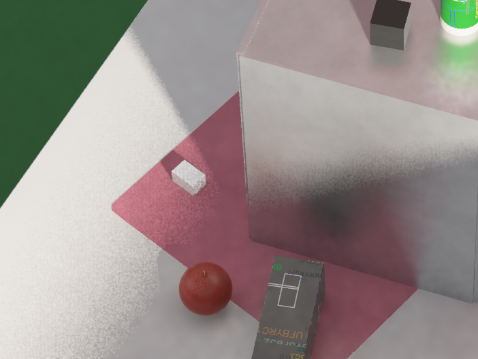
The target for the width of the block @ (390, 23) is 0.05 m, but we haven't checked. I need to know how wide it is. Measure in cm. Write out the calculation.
Depth ≈ 365.4 cm
Opposite edges: (371, 20), (409, 26)
Size in pixels = √((409 - 371)² + (26 - 20)²) = 38 px
Focal length ≈ 2890 px
Physical size = depth · size in pixels / focal length = 365.4 · 38 / 2890 = 4.8 cm
